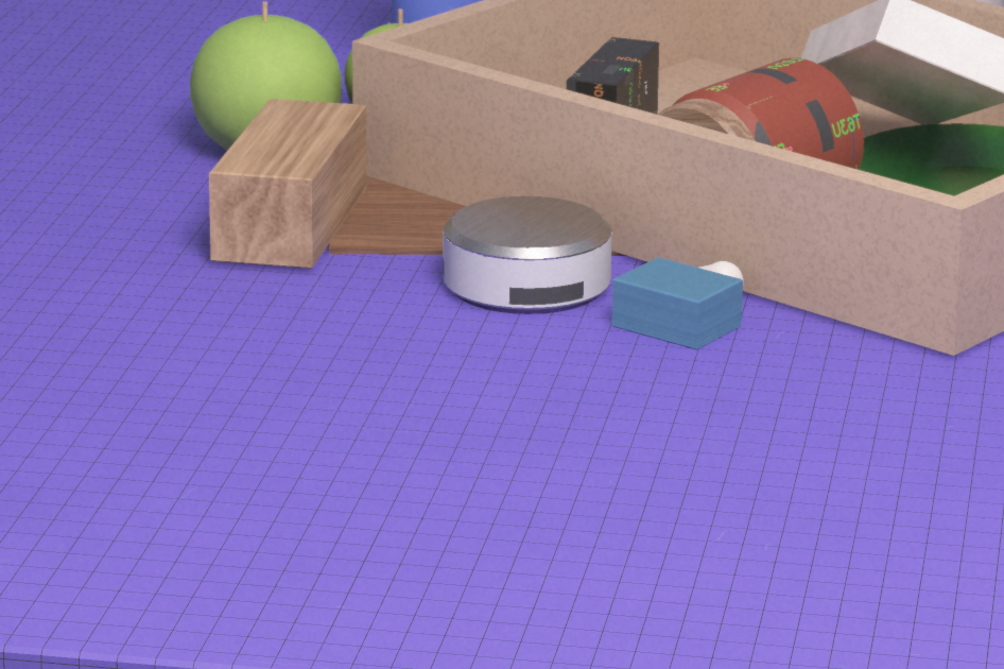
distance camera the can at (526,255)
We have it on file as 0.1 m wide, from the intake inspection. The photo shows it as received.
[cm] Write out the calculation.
Real size ≈ 10.0 cm, as given
Opposite edges: (444, 255), (610, 255)
Size in pixels = 610 − 444 = 166 px
Focal length ≈ 3590 px
Depth = focal length × real size ÷ size in pixels = 3590 × 10.0 ÷ 166 = 216.3 cm
